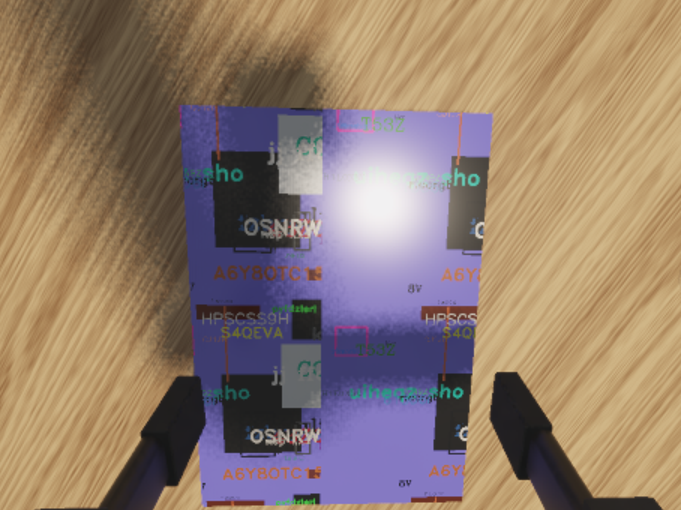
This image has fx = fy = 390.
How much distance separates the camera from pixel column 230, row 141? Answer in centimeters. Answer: 16.3 centimeters
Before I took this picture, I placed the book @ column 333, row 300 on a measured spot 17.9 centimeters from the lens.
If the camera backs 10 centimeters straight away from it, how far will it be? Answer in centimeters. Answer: 27.9 centimeters
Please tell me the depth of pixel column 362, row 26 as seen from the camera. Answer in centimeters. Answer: 17.3 centimeters
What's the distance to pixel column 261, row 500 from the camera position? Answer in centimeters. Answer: 20.4 centimeters
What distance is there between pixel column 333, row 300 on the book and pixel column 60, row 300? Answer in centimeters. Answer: 14 centimeters
